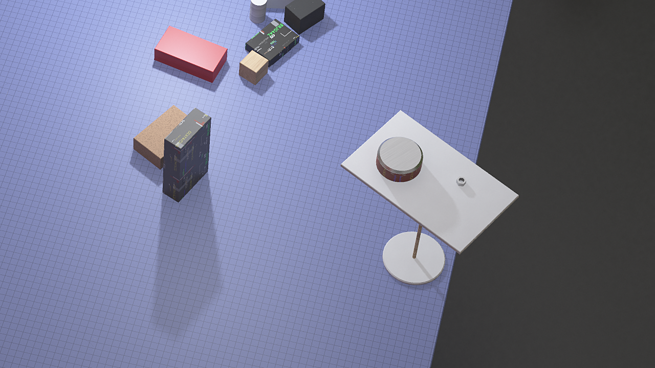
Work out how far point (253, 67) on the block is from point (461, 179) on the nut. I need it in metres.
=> 0.61
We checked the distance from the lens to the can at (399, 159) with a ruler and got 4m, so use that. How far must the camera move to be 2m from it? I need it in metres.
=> 2
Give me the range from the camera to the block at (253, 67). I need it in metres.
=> 4.42
